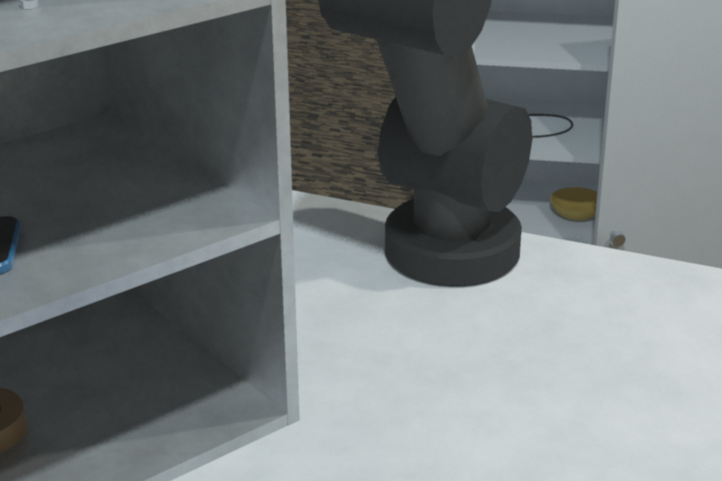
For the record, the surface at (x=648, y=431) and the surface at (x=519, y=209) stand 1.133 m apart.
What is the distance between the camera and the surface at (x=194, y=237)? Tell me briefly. The camera is 0.692 m from the surface at (x=194, y=237).
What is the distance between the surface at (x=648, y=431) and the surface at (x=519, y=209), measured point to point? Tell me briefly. The answer is 1.133 m.
